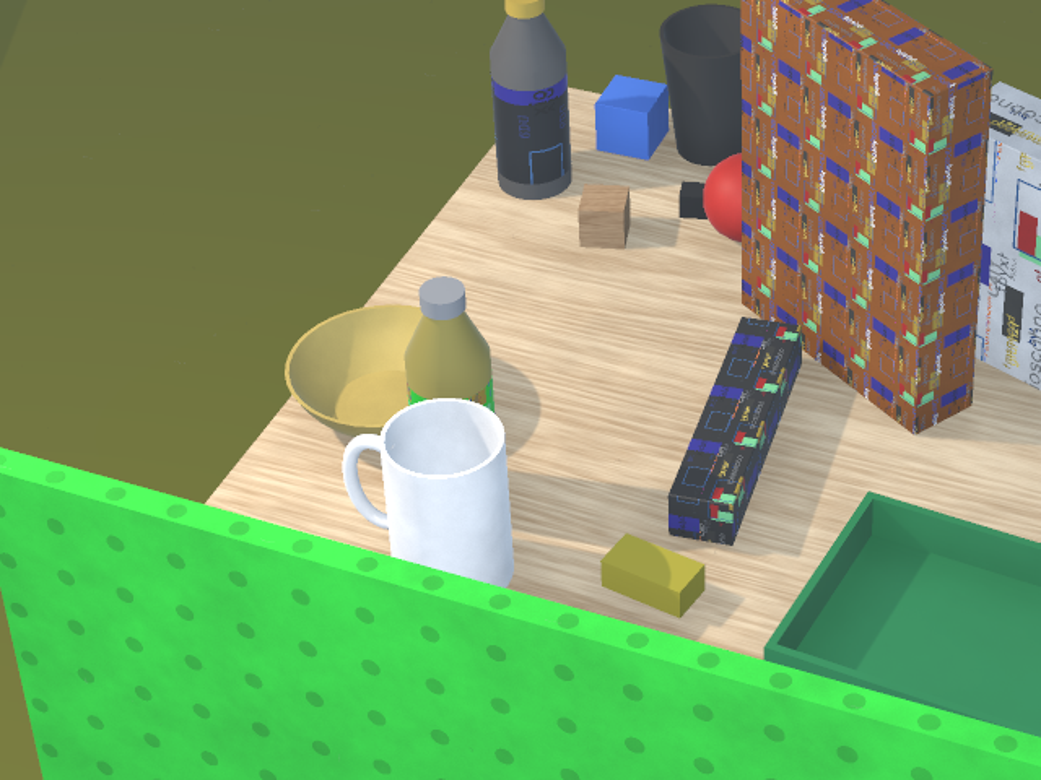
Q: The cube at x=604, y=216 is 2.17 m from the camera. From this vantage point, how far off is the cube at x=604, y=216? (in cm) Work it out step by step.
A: Distance ≈ 217.0 cm (as stated)
So the depth is 217.0 cm.
